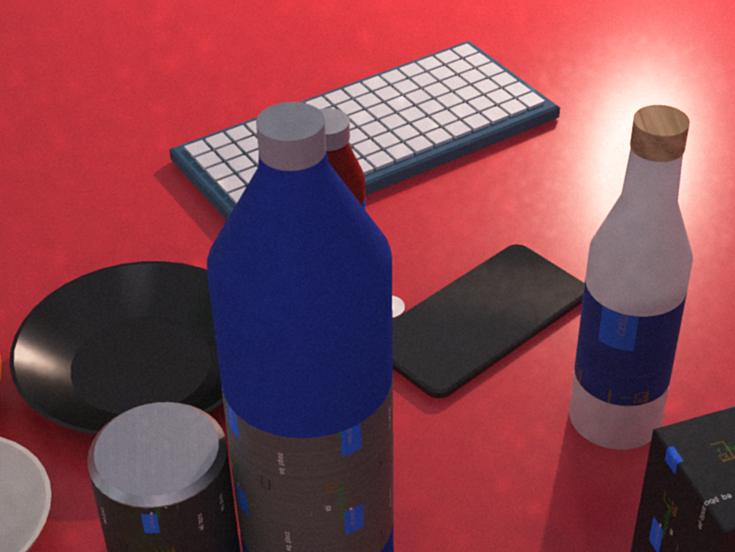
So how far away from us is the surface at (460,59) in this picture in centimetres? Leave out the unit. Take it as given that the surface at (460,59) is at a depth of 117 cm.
117
